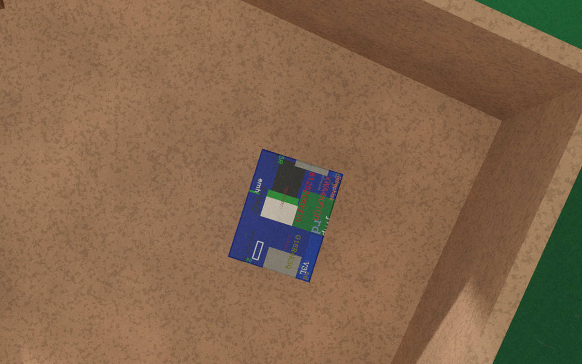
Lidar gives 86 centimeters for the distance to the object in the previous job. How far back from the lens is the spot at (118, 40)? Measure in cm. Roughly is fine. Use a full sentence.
Seen from the camera, the spot at (118, 40) lies at a depth of 54 centimeters.
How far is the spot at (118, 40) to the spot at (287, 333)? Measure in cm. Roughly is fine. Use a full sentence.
The direct distance between the spot at (118, 40) and the spot at (287, 333) works out to 22 centimeters.
